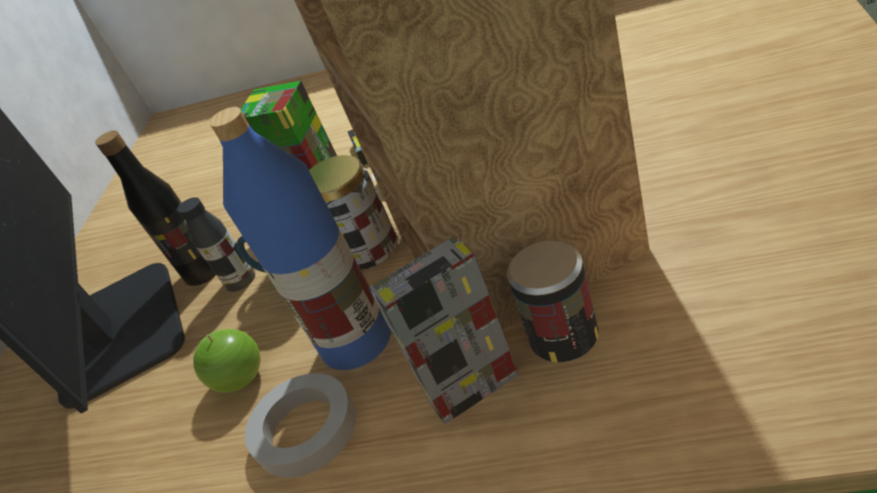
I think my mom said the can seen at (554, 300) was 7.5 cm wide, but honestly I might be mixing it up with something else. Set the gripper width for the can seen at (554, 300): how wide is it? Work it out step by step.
Depth ≈ 71.1 cm
Edge pixels: (520, 313), (588, 290)
Size in pixels = √((588 - 520)² + (313 - 290)²) = 72 px
Focal length ≈ 730 px
True size = depth · size in pixels / focal length = 71.1 · 72 / 730 = 7.0 cm
